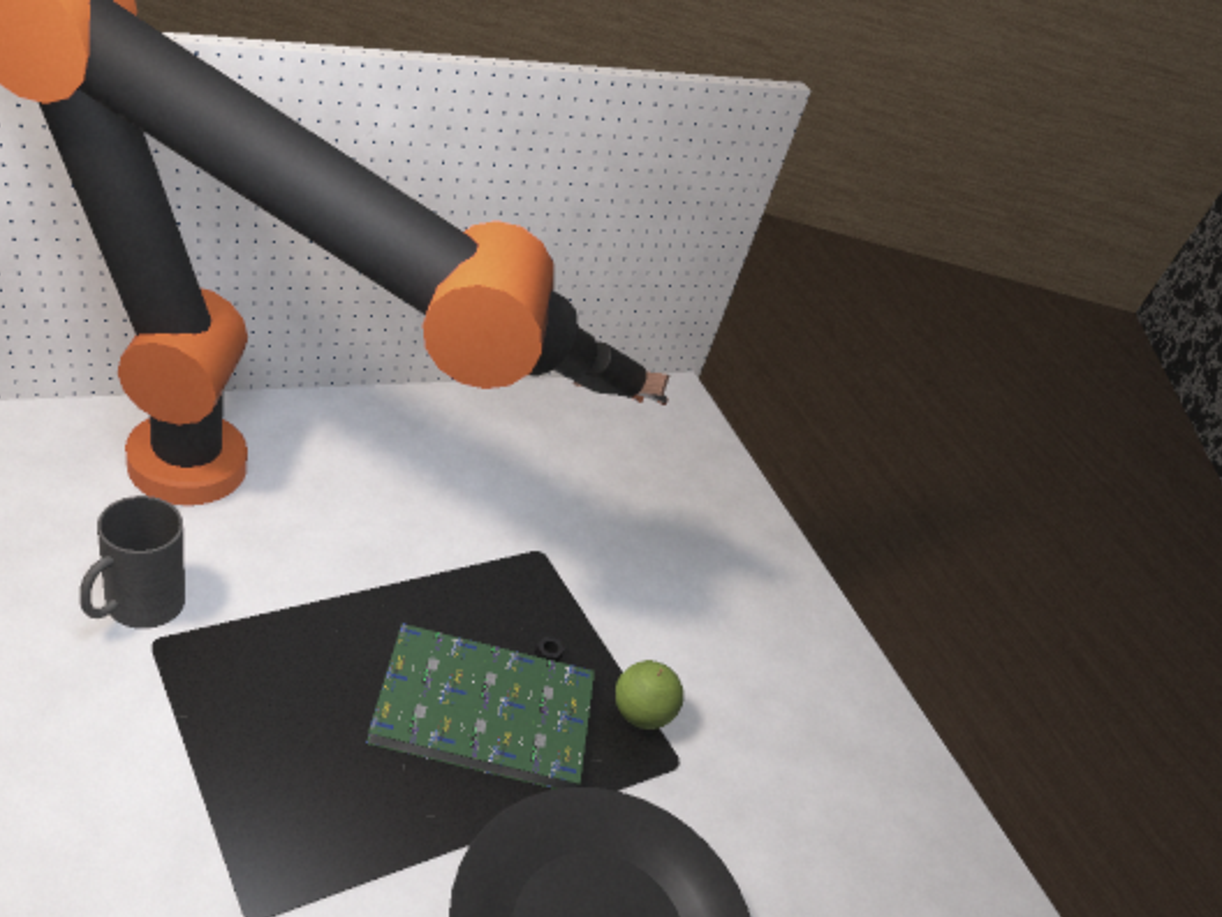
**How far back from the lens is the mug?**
99.5 cm

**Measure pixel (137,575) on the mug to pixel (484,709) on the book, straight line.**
34.8 cm

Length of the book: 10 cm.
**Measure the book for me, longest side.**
10 cm

